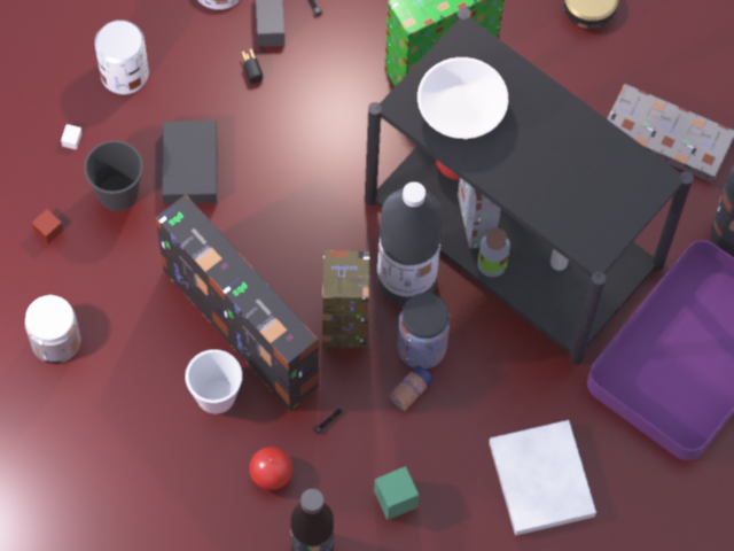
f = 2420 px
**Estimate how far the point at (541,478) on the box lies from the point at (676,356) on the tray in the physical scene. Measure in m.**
0.29 meters

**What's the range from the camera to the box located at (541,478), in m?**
3.5 meters

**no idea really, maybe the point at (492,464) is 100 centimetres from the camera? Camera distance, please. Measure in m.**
3.52 meters

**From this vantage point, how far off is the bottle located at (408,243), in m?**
3.4 meters

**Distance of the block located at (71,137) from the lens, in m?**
3.69 meters

